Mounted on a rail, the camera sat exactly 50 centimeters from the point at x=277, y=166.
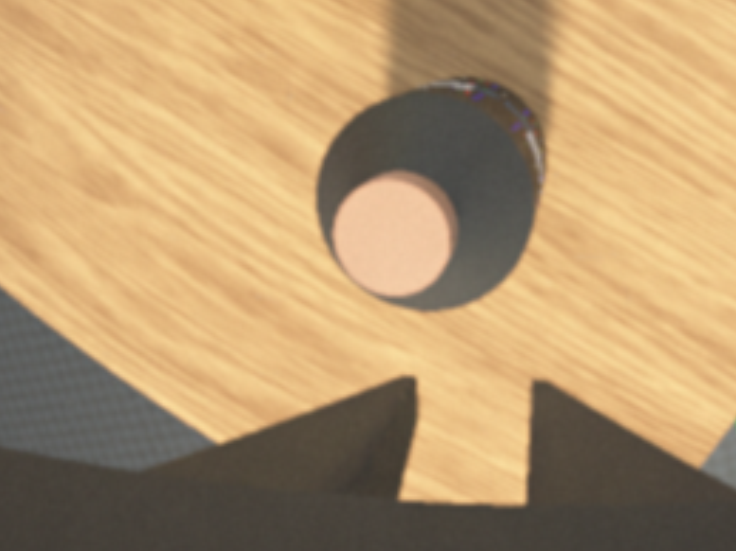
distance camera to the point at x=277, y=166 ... 50 centimeters.
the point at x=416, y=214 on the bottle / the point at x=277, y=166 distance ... 23 centimeters.
